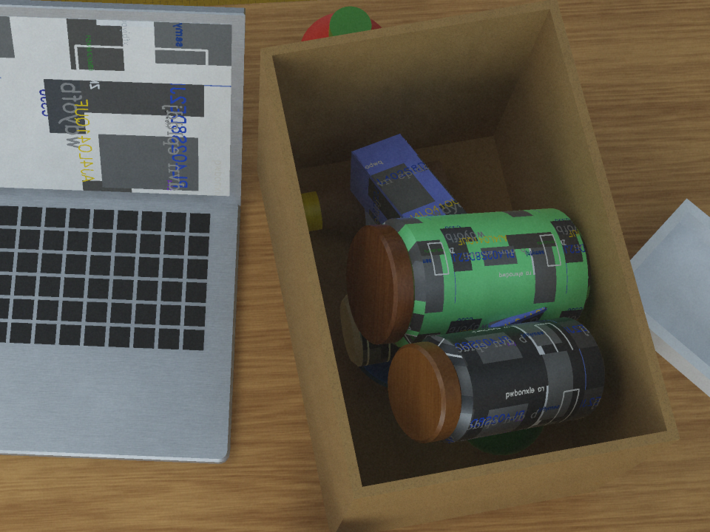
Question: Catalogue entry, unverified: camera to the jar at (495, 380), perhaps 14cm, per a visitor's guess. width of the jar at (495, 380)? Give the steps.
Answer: Distance from the camera ≈ 87.0 cm
Edges: (487, 328), (505, 432)
Span in the image = √((505 - 487)² + (432 - 328)²) = 106 px
Focal length ≈ 1400 px
True span = distance from the camera · span in the image / focal length = 87.0 · 106 / 1400 = 6.6 cm
